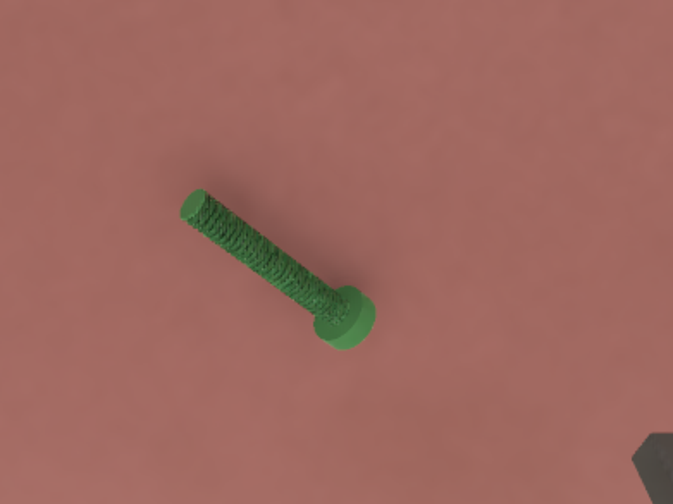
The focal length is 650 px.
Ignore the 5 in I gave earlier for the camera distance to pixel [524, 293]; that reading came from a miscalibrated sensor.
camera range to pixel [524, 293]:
7 in
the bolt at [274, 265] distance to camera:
6 in
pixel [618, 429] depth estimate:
9 in
